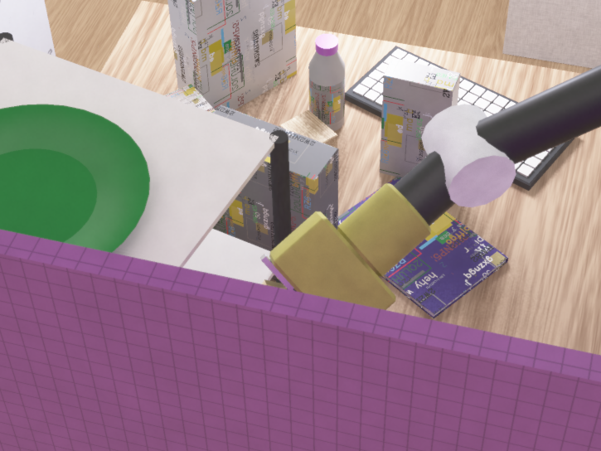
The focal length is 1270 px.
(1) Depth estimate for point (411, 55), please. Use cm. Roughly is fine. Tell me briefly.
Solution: The camera is 184 cm from point (411, 55).
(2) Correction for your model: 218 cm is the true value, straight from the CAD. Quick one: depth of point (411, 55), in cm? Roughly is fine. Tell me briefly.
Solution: 218 cm.
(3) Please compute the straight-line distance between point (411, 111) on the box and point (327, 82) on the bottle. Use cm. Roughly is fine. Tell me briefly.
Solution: It comes to 17 cm.
